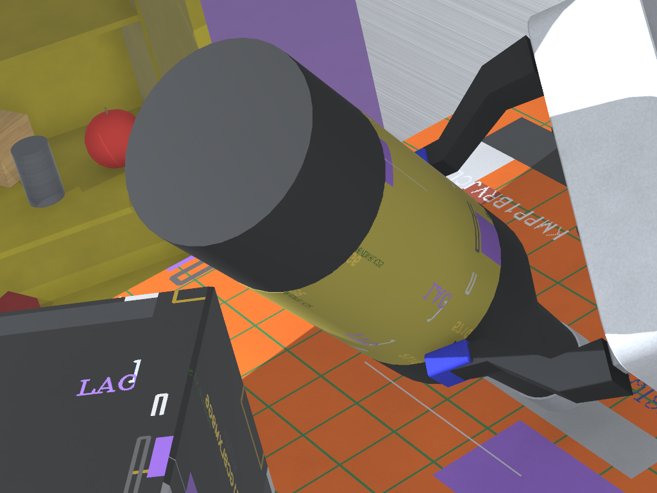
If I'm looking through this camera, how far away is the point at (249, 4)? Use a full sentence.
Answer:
The range from the camera to the point at (249, 4) is 3142 millimeters.
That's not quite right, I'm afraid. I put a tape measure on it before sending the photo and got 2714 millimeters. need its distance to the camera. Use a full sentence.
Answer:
Seen from the camera, the point at (249, 4) lies at a depth of 2714 millimeters.
